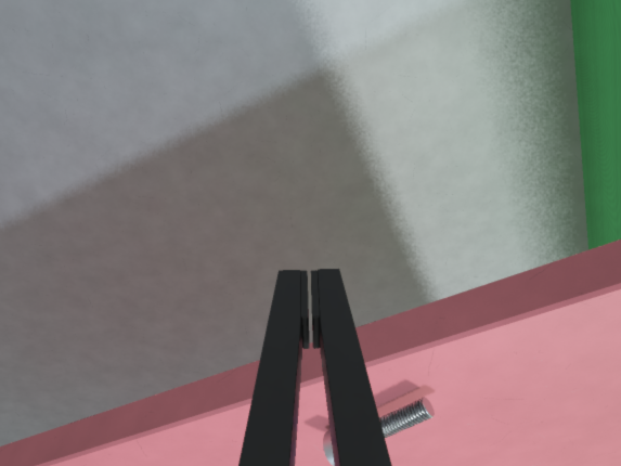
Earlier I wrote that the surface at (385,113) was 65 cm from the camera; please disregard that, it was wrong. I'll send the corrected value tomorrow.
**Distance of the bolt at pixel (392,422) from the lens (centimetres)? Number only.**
25

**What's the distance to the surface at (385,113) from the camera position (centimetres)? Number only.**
93.7

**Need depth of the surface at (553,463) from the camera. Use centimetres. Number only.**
33.2

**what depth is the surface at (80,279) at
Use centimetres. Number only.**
120.7

